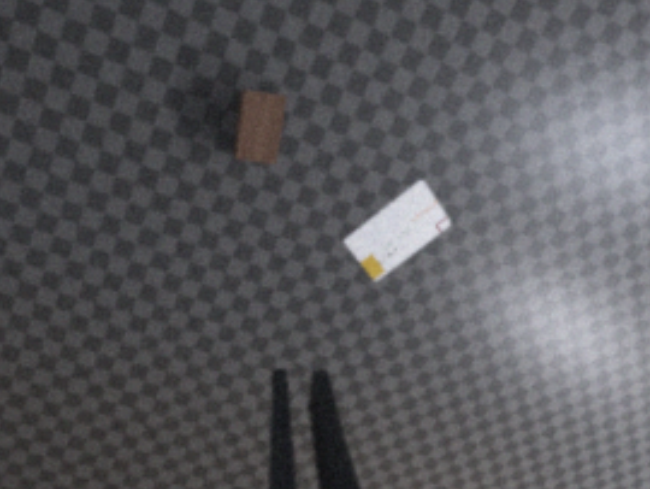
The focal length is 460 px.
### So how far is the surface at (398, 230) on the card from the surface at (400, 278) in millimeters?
Estimated: 49 millimeters.

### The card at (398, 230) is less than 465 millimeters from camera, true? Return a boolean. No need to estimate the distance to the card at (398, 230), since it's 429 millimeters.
True.

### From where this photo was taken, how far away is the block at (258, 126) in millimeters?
That's 337 millimeters.

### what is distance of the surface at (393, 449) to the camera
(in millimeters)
That's 517 millimeters.

